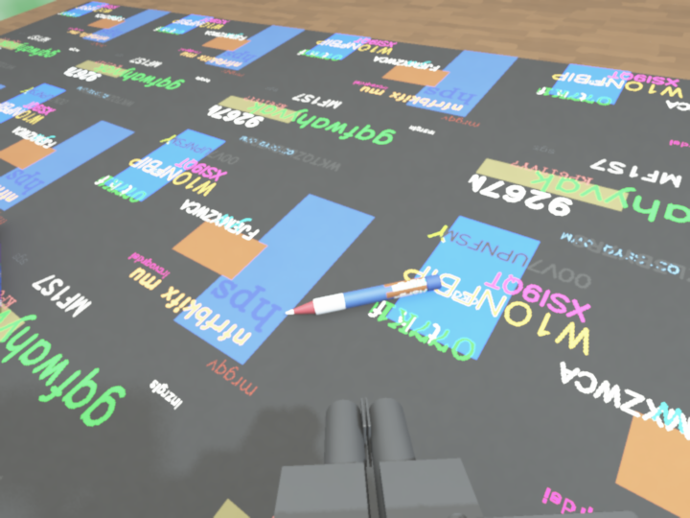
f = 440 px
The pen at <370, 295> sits 27.8 cm from the camera.
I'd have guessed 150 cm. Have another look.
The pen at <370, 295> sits 27.8 cm from the camera.
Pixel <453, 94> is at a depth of 46.3 cm.
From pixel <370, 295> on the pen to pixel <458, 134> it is 21.2 cm.
